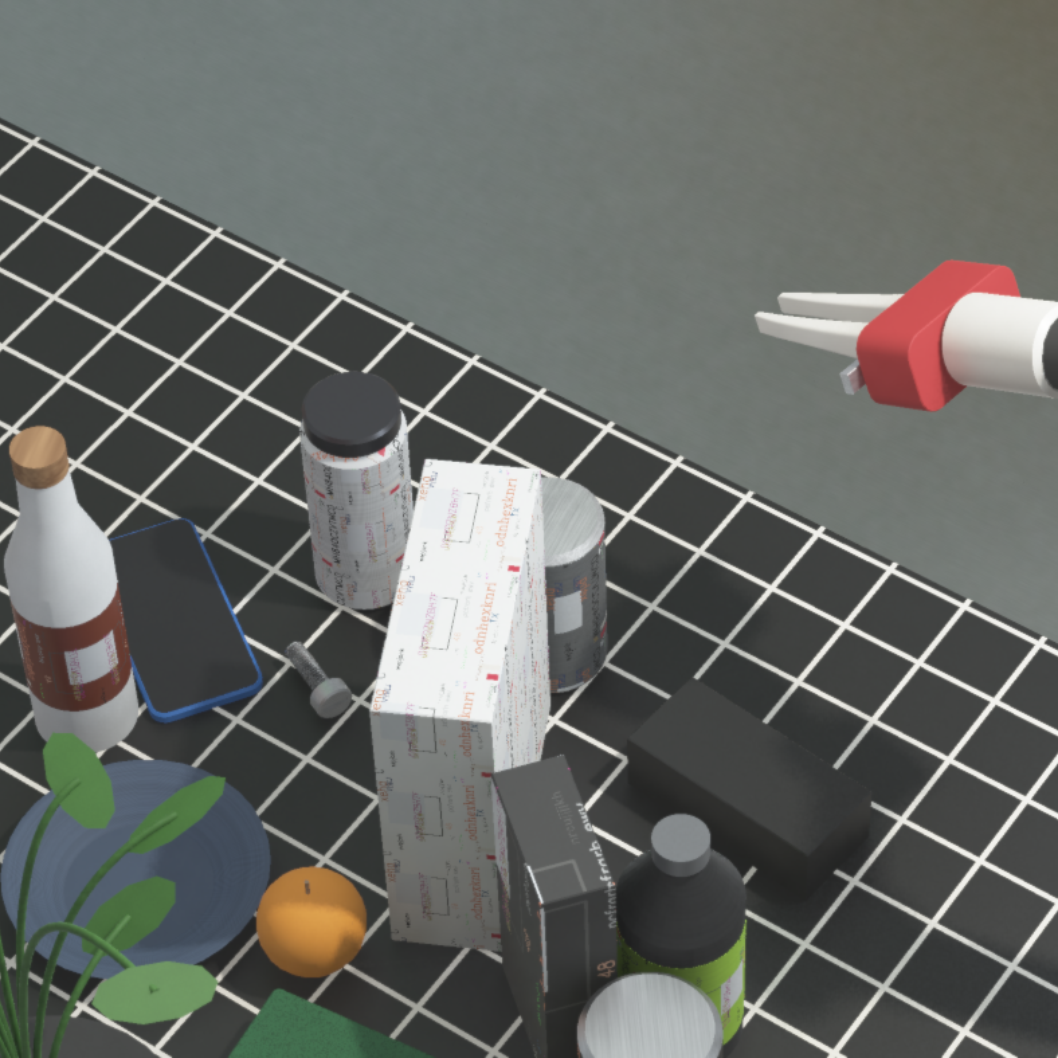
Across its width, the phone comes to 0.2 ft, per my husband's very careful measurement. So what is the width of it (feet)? 0.2 ft
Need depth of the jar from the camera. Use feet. 7.1 ft
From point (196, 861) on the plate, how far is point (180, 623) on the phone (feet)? 0.5 ft
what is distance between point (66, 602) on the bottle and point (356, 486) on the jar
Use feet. 0.6 ft
